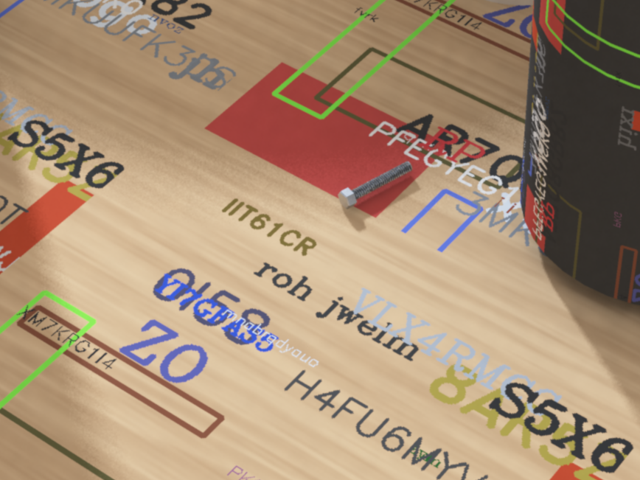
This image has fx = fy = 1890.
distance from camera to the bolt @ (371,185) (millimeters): 507
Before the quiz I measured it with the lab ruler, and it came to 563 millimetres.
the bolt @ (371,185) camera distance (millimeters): 563
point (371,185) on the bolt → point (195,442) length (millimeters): 104
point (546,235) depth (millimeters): 532
